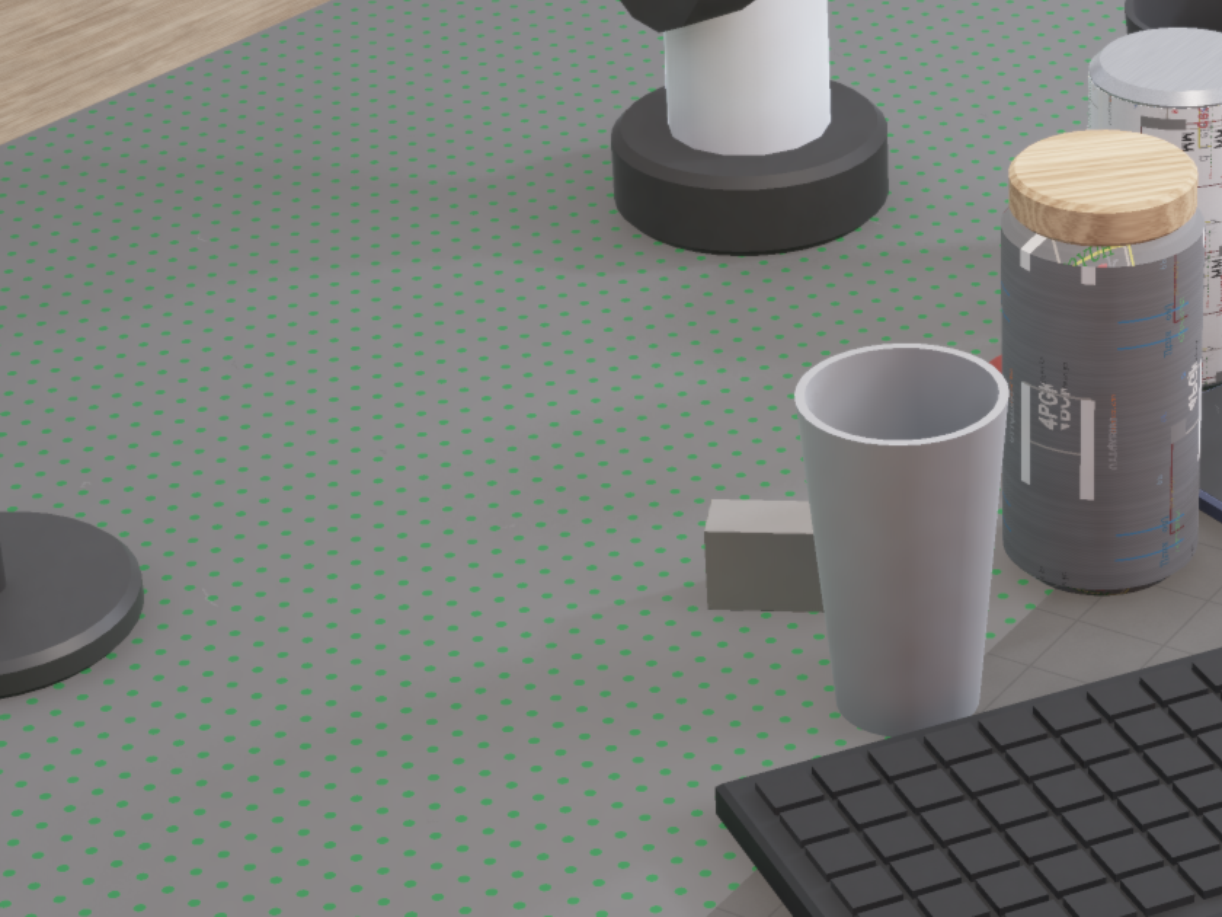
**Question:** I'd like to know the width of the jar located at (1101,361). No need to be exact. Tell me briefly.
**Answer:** Somewhere near 7 cm.

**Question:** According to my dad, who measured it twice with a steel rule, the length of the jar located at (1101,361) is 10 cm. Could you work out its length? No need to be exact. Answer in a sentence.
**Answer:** The answer is 10 cm.

